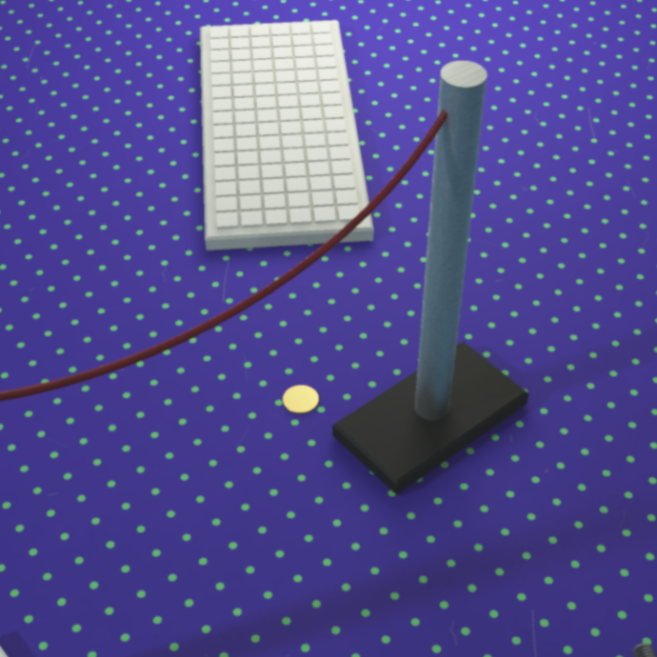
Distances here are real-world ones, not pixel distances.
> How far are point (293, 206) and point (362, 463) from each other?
25 cm
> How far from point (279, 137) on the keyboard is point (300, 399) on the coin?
28 cm
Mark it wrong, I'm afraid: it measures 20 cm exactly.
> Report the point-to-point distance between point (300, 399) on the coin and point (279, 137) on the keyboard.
20 cm
